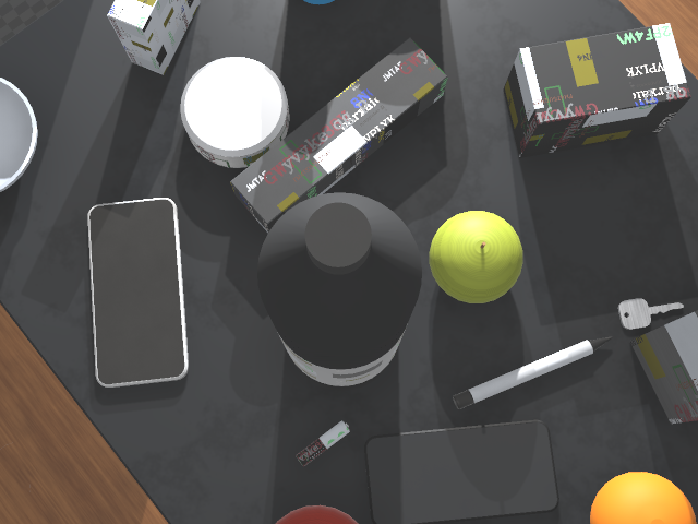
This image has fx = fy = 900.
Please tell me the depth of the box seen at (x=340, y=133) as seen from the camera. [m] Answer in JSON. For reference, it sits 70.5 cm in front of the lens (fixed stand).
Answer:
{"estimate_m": 0.705}
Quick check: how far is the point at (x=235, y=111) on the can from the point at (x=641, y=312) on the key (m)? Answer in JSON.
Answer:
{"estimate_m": 0.357}
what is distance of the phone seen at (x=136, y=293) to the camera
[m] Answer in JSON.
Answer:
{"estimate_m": 0.707}
